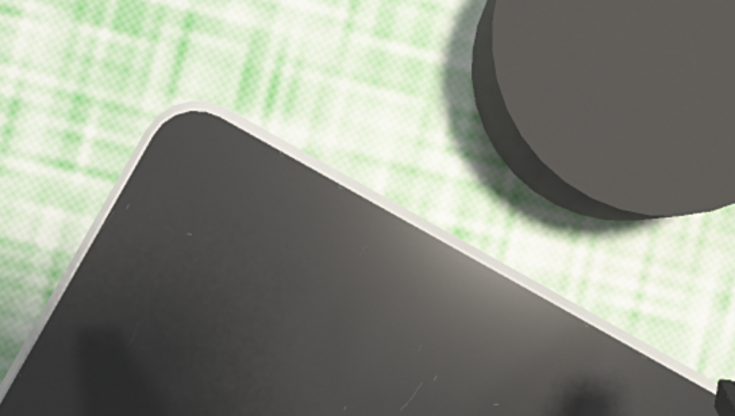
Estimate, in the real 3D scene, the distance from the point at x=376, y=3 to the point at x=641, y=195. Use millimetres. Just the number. 61
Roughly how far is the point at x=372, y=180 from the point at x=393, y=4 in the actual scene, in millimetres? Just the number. 33
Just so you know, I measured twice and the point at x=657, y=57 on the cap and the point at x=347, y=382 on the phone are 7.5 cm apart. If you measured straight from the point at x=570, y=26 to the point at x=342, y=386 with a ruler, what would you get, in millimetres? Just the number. 72
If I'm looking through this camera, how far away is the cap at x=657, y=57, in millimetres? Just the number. 149
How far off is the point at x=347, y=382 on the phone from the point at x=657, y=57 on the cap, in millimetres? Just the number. 75
